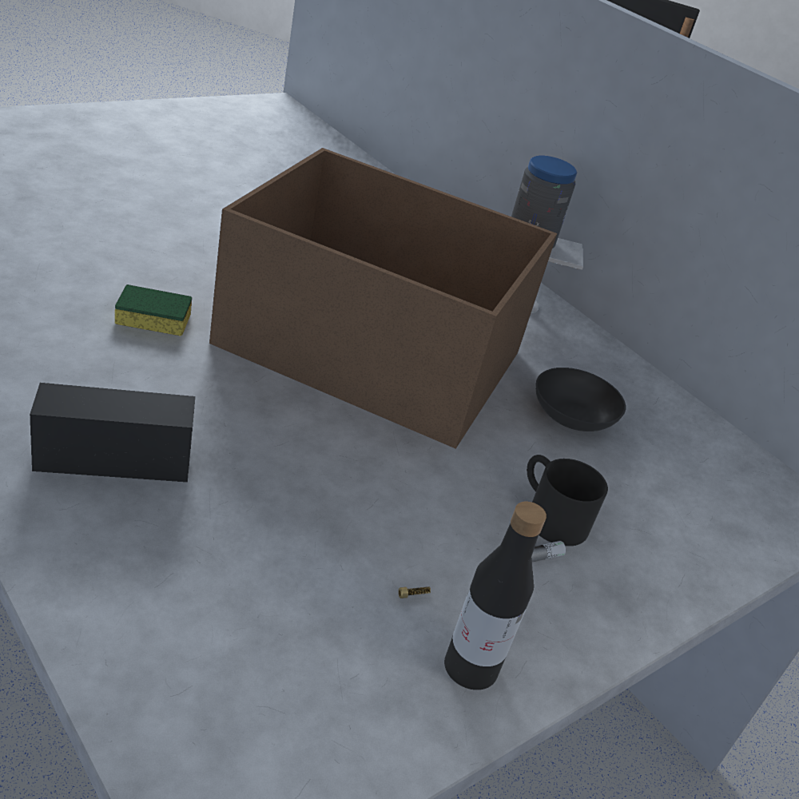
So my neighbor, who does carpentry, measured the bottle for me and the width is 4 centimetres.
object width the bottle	4 centimetres
